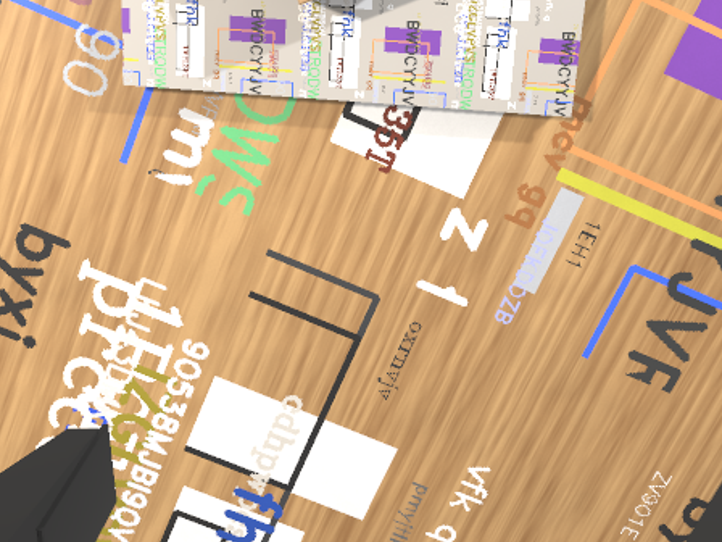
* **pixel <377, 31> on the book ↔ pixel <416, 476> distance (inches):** 8.5
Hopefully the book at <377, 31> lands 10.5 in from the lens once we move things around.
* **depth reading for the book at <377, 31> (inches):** 16.5
